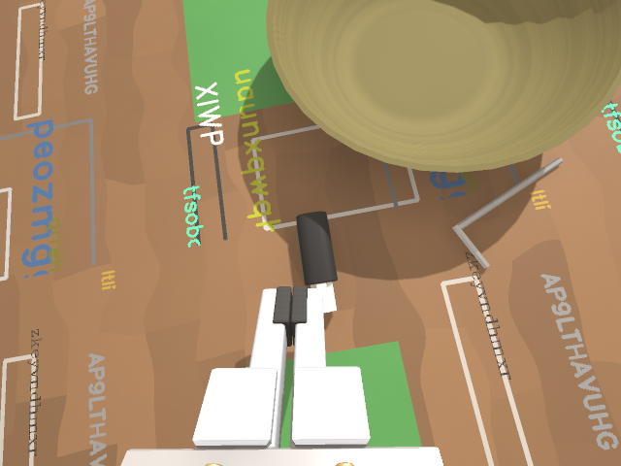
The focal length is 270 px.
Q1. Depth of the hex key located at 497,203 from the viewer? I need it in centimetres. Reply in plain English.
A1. The depth of the hex key located at 497,203 is 15.1 cm.

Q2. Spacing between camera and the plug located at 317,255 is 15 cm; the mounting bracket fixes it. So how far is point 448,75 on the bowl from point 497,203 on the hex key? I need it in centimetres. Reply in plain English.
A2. Going straight from point 448,75 on the bowl to point 497,203 on the hex key covers 8.8 cm.

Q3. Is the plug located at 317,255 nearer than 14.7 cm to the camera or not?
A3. no

